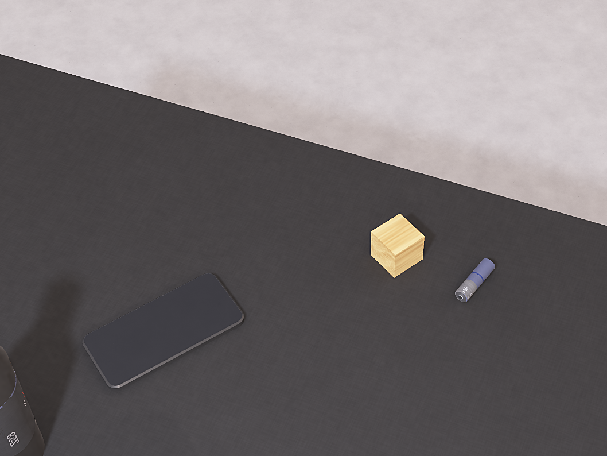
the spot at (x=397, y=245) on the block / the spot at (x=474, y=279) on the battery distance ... 8 cm
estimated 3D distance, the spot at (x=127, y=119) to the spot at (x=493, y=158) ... 133 cm
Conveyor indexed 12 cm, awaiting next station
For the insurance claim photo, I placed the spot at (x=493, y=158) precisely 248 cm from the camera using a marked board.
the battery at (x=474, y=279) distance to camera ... 112 cm
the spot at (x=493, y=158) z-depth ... 248 cm
